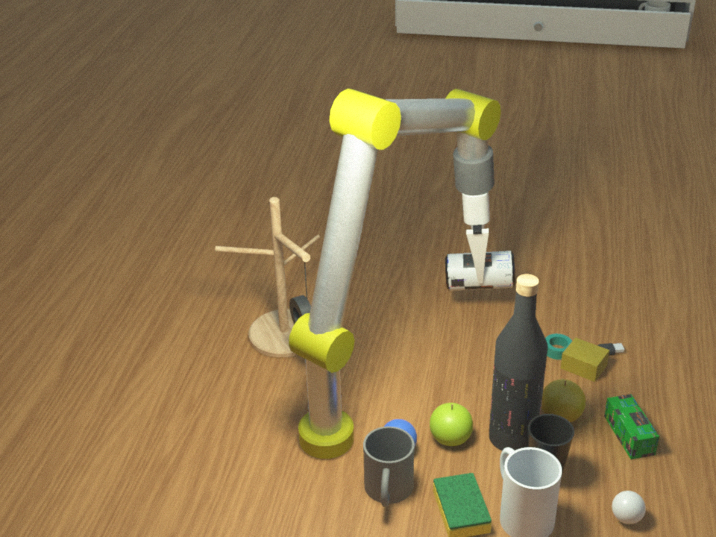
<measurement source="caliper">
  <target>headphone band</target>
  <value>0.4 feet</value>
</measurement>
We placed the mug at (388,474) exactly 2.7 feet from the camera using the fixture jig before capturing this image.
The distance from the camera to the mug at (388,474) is 2.7 feet.
